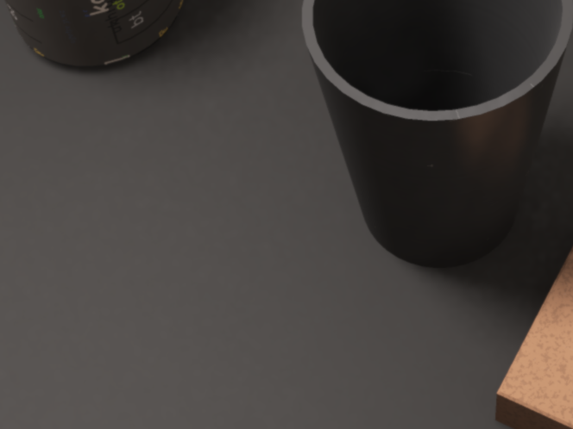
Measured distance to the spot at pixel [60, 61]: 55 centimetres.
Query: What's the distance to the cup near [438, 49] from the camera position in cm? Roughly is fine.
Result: Approximately 48 centimetres
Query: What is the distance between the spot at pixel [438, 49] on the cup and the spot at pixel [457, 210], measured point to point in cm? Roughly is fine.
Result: Approximately 6 centimetres
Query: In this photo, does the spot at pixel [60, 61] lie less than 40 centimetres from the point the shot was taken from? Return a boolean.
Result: False
